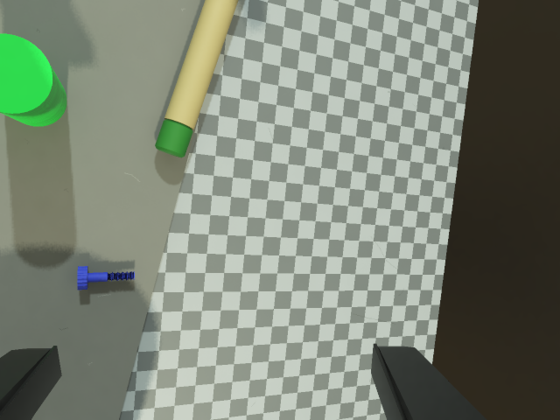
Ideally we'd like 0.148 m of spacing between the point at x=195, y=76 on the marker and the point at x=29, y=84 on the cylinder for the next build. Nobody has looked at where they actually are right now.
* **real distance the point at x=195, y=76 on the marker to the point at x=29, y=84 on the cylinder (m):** 0.068
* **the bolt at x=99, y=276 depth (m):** 0.177
